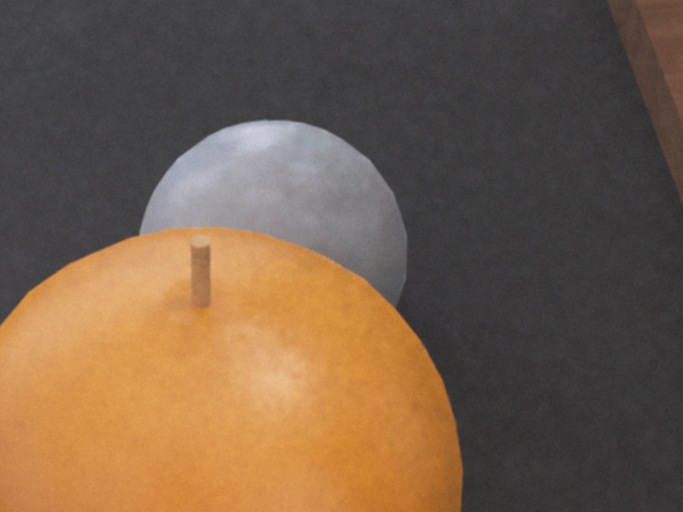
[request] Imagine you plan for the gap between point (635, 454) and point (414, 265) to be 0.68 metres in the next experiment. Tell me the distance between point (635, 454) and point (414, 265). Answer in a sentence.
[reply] I get 0.05 metres.
